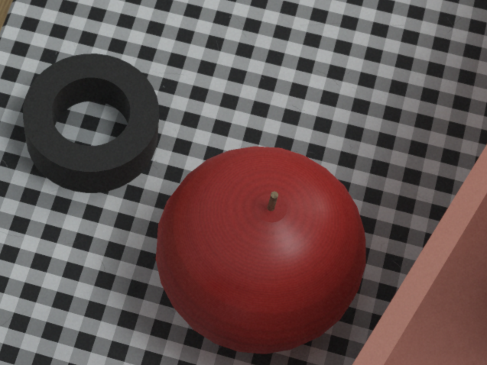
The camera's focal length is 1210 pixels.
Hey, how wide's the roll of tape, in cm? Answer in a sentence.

The width of the roll of tape is 5.4 centimeters.

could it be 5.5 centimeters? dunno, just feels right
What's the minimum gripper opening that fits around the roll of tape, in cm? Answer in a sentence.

Width-wise, the roll of tape comes in at 5.4 centimeters.

